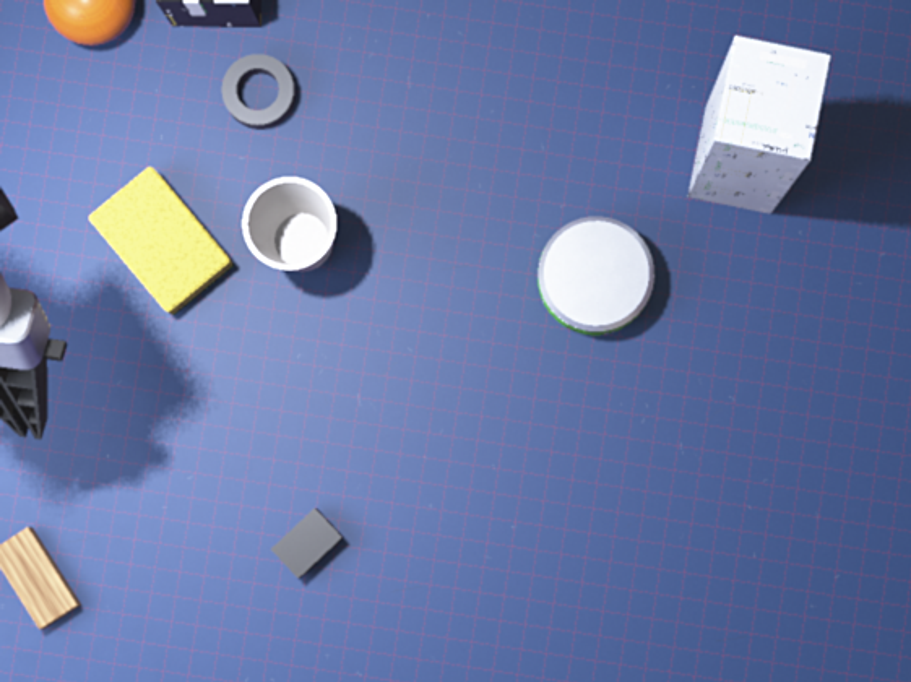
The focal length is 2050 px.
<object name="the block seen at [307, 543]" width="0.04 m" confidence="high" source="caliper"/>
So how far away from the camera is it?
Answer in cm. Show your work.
True span ≈ 4.0 cm, as given
Edges: (293, 528), (320, 557)
Span in the image = √((320 − 293)² + (557 − 528)²) = 40 px
Depth = focal length × true span / span in the image = 2050 × 4.0 / 40 = 205.0 cm
